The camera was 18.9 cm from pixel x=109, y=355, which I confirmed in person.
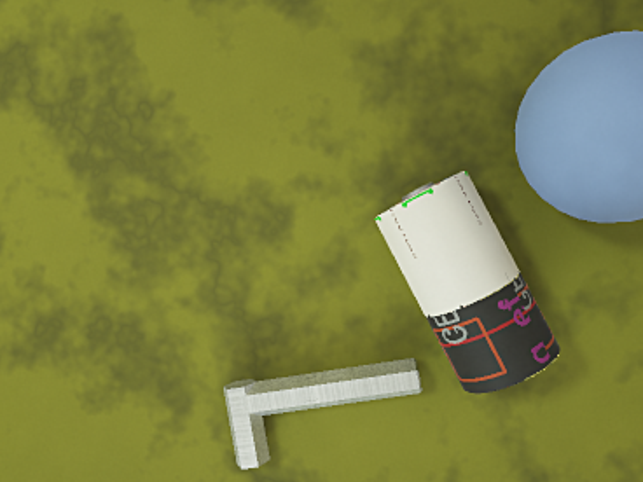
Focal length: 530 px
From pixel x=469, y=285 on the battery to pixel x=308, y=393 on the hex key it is 6.3 cm.
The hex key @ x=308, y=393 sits 17.1 cm from the camera.
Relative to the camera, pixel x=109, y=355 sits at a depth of 18.9 cm.
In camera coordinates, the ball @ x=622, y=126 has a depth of 12.3 cm.
